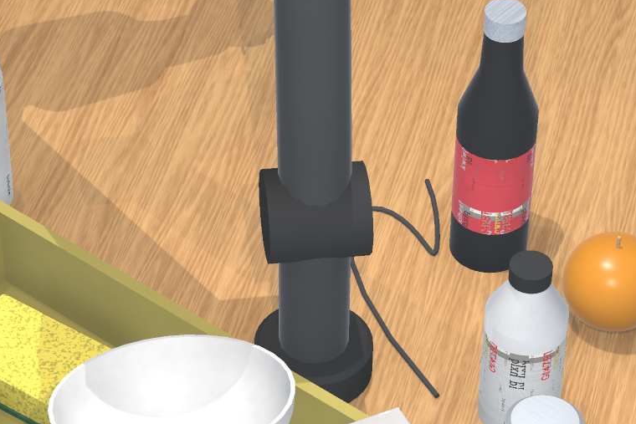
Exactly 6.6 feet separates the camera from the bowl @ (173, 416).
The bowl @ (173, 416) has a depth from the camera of 6.6 feet.
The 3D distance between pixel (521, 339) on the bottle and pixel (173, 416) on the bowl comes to 0.9 feet.
